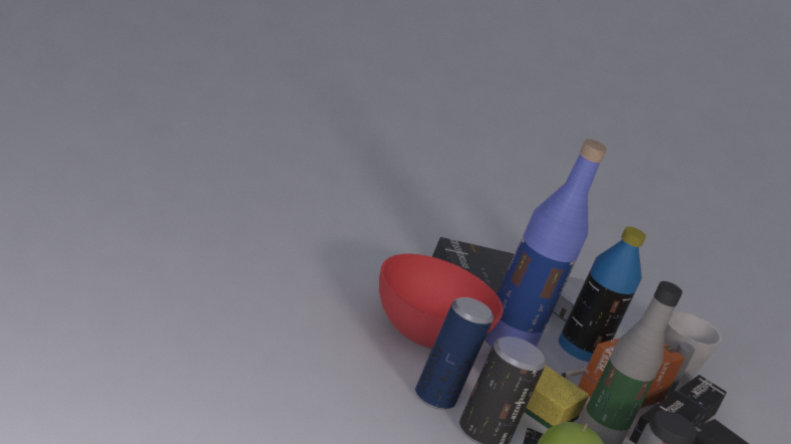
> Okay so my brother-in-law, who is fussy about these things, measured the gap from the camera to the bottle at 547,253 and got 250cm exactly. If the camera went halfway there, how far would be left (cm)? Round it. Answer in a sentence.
It works out to 125cm.
